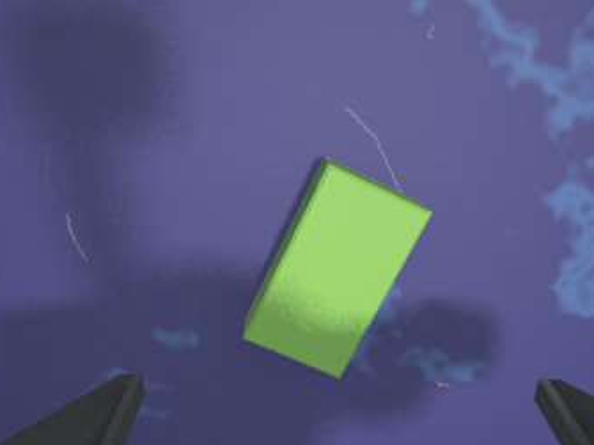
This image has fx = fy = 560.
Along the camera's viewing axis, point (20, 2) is 18 centimeters out.
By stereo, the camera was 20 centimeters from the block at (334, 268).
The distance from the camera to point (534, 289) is 23 centimeters.
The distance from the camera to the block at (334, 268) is 20 centimeters.
